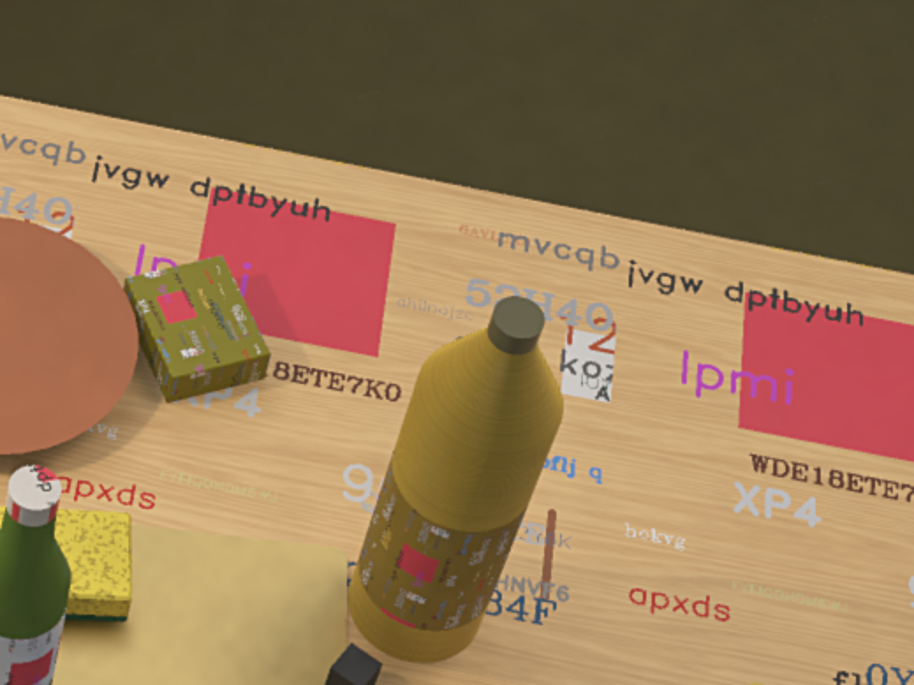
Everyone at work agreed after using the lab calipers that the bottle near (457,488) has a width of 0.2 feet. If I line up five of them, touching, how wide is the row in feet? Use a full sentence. That comes to 1 foot.
